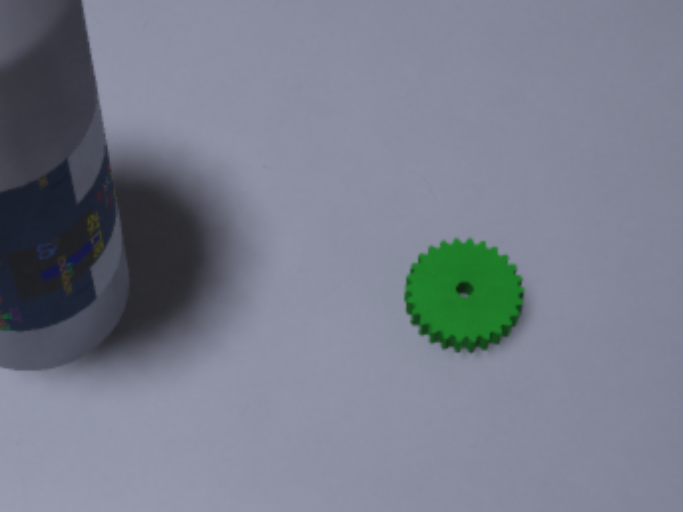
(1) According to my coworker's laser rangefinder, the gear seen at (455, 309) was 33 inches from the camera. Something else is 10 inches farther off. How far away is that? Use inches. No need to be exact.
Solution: 43
